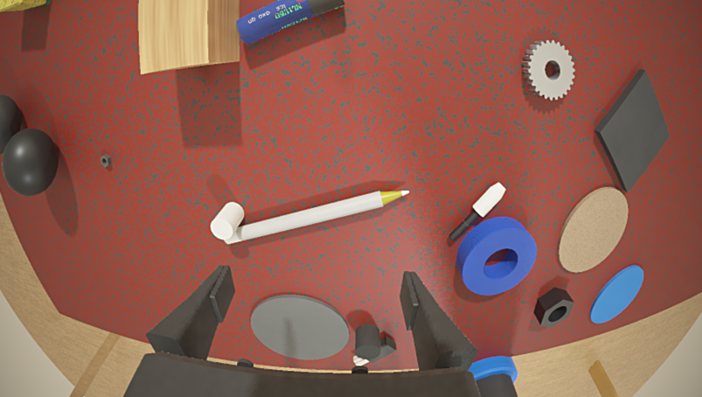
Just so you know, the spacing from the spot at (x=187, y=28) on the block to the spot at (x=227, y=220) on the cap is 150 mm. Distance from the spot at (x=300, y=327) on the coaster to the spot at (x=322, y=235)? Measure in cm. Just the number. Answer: 12.8
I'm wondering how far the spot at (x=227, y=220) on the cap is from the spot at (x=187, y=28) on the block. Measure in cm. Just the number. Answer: 15
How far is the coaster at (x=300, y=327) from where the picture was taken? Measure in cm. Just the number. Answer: 32
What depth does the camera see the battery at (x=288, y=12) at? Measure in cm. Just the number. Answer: 17.2
